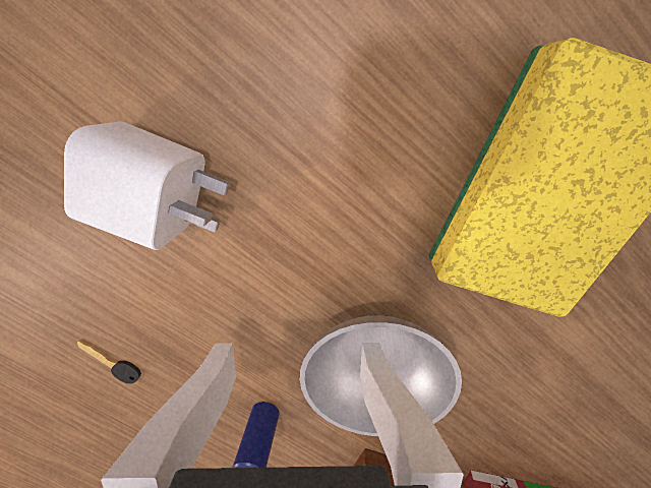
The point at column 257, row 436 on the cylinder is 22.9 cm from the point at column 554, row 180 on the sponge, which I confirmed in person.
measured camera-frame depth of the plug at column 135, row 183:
12.9 cm
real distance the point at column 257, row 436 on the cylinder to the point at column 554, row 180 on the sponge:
22.9 cm
